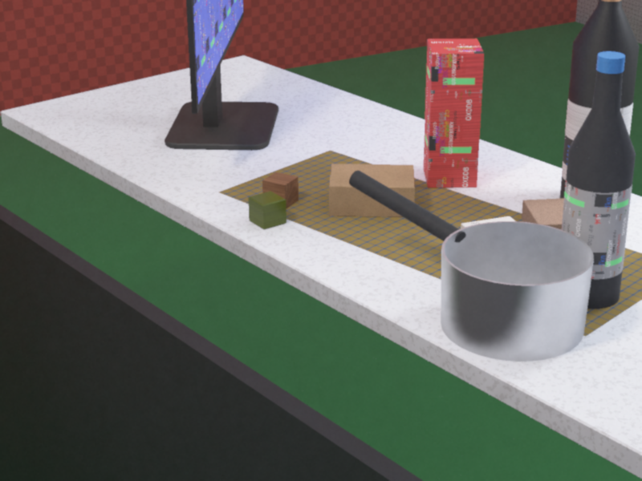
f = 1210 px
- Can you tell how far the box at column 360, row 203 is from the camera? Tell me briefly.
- Approximately 168 centimetres.
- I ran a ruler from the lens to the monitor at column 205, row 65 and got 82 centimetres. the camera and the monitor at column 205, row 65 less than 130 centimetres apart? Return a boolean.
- True
